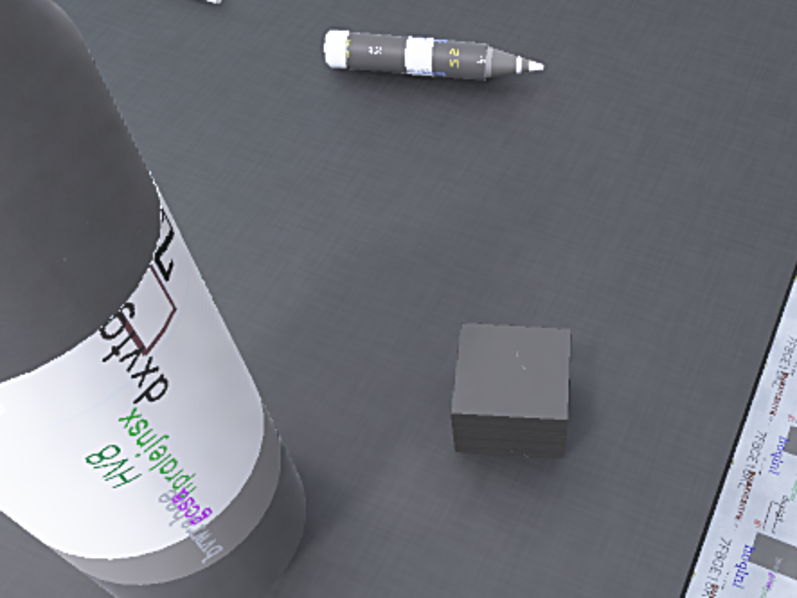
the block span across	4.1 centimetres
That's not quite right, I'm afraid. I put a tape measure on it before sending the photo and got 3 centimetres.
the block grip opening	3 centimetres
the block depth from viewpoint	22.3 centimetres
